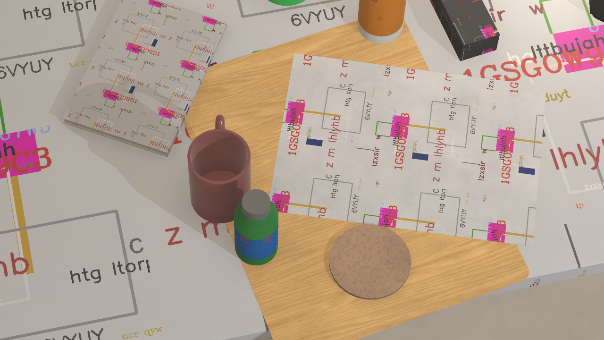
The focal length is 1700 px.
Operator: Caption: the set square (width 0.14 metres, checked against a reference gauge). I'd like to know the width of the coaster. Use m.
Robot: approximately 0.09 metres
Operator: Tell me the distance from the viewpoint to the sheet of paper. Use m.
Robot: approximately 1.93 metres
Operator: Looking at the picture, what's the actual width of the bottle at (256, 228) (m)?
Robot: approximately 0.05 metres
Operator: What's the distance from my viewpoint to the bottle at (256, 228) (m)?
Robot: approximately 1.79 metres
